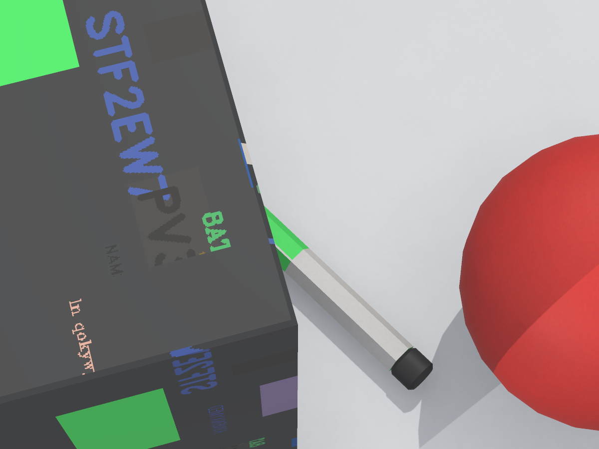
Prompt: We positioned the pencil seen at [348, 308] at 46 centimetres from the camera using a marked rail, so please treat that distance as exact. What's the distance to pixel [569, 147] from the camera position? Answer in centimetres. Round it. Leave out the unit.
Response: 42

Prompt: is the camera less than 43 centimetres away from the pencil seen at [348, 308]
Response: no

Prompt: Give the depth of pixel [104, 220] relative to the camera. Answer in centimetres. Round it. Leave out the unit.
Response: 23

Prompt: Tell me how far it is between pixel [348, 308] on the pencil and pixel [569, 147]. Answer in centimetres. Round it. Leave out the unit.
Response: 8

